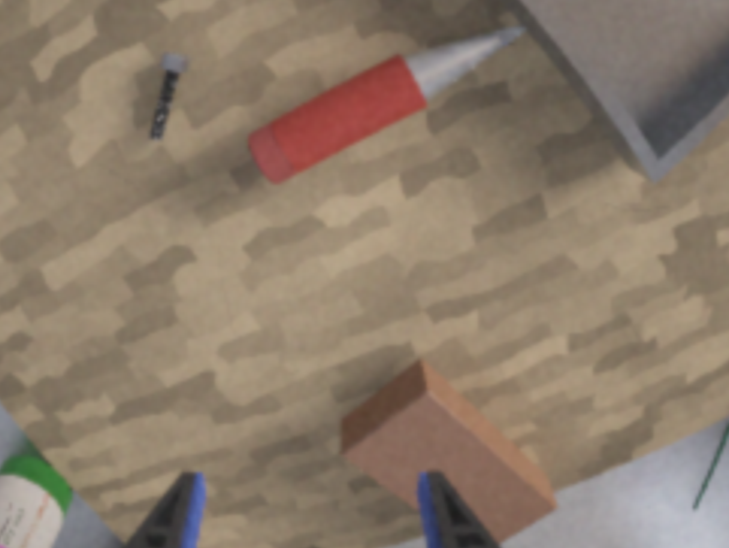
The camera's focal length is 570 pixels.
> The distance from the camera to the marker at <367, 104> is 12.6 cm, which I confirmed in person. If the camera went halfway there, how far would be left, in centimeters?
6.3
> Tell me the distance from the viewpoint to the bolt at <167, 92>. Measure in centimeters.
13.1
